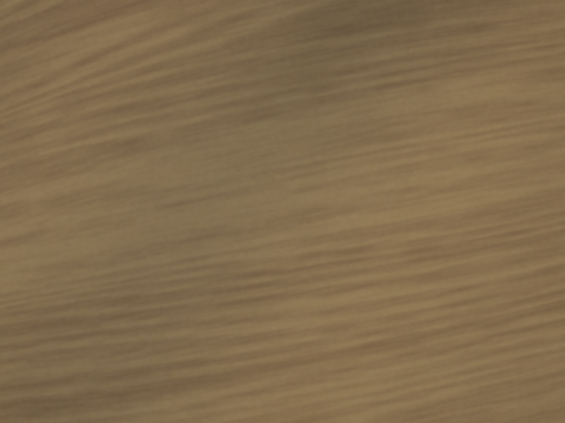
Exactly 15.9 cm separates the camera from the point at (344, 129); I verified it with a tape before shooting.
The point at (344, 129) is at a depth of 15.9 cm.
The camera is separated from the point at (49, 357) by 17.9 cm.
